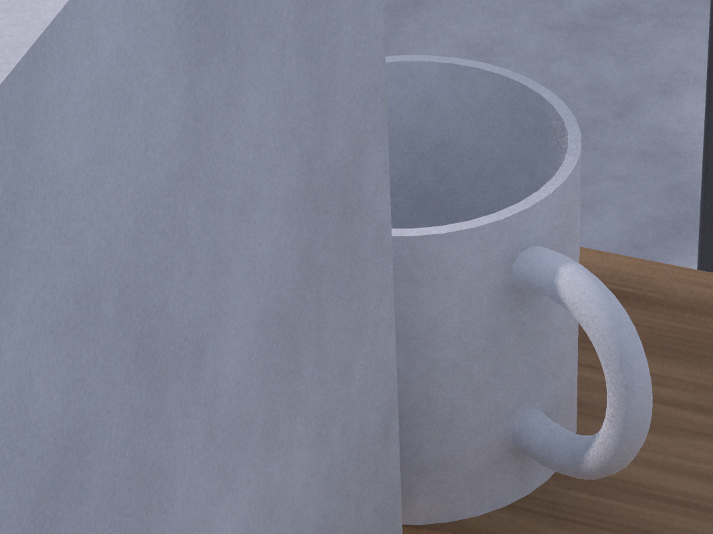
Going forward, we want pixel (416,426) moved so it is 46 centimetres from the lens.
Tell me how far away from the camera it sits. 54 centimetres
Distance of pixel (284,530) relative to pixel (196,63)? 11.4 centimetres
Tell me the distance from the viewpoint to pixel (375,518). 50.9 centimetres
